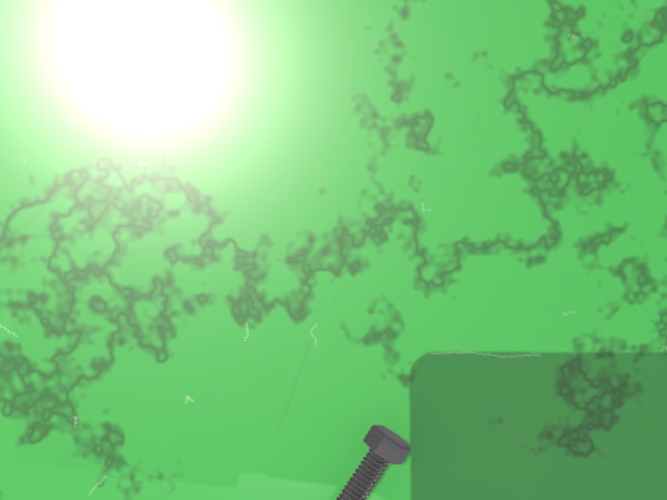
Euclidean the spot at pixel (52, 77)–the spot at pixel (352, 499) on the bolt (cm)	11.7
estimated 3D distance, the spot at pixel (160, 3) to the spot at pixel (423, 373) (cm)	10.3
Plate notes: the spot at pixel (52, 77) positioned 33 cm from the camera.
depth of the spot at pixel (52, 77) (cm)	33
